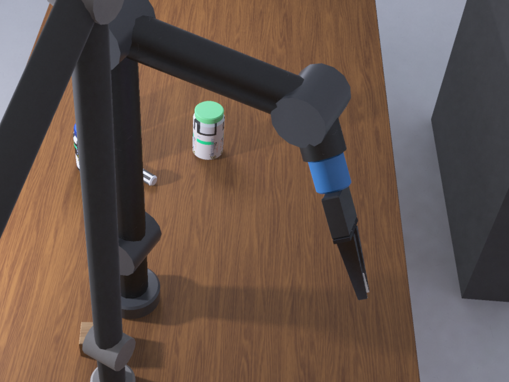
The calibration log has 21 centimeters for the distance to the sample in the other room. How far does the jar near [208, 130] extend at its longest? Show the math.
Distance from the camera ≈ 170.6 cm
Opposite edges: (208, 159), (209, 101)
Apparent size = √((209 - 208)² + (159 - 101)²) = 58 px
Focal length ≈ 810 px
True size = distance from the camera · apparent size / focal length = 170.6 · 58 / 810 = 12.2 cm
